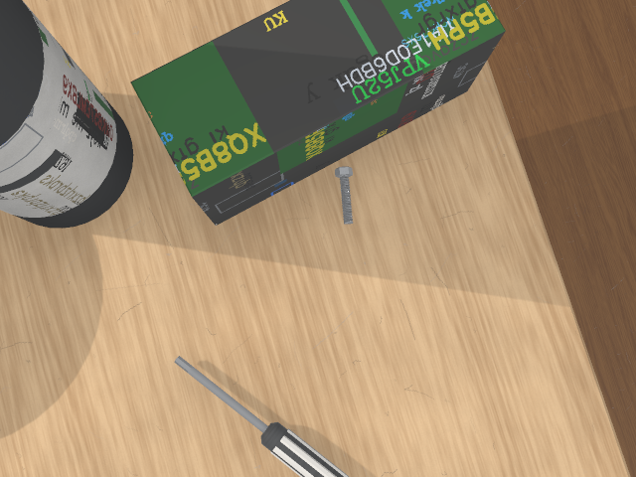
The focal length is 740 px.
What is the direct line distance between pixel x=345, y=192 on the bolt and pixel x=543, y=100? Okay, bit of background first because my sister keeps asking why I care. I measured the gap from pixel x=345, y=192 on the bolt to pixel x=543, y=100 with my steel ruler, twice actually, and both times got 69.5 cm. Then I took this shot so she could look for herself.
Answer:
69.5 cm.
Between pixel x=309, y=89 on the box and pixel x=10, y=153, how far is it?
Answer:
10.8 cm.
